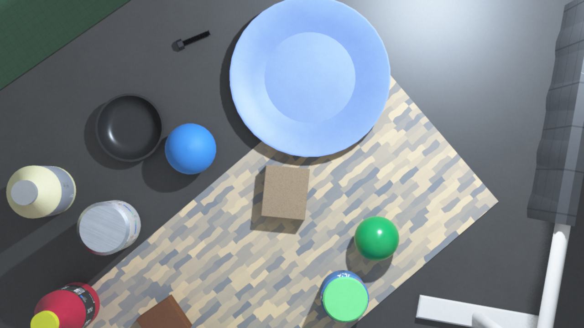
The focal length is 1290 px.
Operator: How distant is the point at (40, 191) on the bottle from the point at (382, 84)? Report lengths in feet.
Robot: Roughly 1.5 feet.
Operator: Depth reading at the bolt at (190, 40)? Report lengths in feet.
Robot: Roughly 5.6 feet.
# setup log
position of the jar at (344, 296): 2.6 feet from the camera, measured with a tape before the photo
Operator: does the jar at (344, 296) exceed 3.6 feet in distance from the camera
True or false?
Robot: False.
